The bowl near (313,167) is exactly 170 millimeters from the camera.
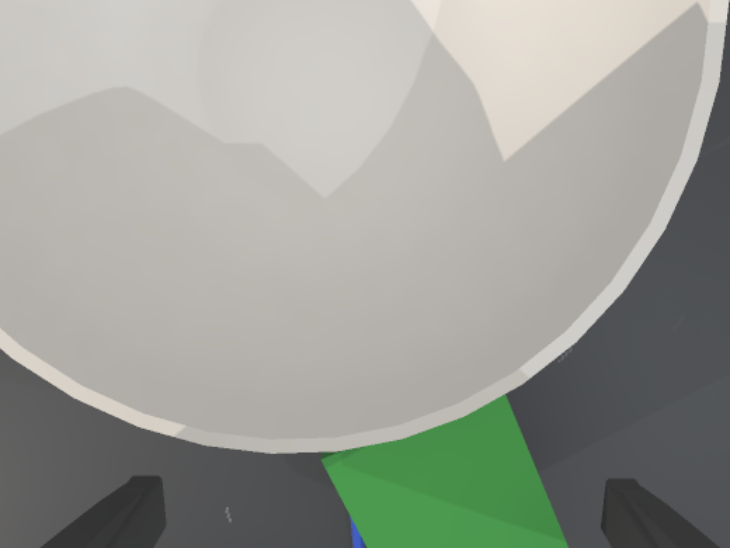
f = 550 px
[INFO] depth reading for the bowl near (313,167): 170 millimeters.
